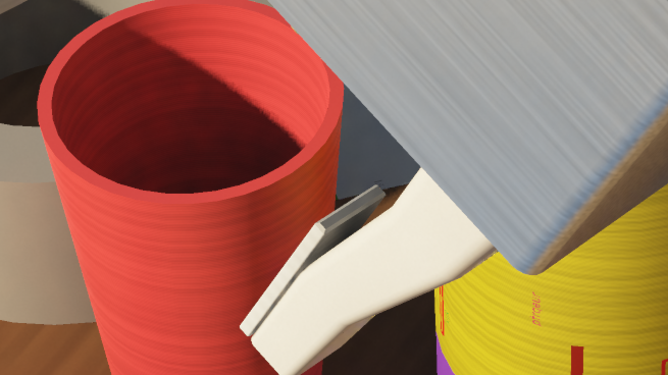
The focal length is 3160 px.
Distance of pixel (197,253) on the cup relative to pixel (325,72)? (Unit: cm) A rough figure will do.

about 5 cm

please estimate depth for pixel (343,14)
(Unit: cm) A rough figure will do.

about 43 cm

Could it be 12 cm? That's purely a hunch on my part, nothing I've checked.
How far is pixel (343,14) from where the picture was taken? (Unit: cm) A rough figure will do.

about 43 cm

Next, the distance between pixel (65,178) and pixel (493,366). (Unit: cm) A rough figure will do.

about 10 cm

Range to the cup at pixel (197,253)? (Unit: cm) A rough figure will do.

about 66 cm

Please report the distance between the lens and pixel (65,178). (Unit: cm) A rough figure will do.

about 66 cm

